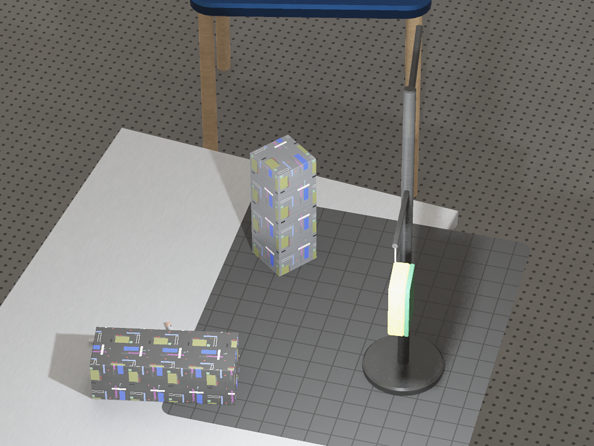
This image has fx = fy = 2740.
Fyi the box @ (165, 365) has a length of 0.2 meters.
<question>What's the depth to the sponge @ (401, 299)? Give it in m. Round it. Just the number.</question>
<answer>3.4</answer>
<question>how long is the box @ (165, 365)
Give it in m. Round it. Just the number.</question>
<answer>0.2</answer>
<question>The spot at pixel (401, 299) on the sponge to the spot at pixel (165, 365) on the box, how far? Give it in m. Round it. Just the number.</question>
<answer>0.4</answer>
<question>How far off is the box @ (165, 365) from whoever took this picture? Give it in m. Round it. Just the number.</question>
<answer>3.7</answer>
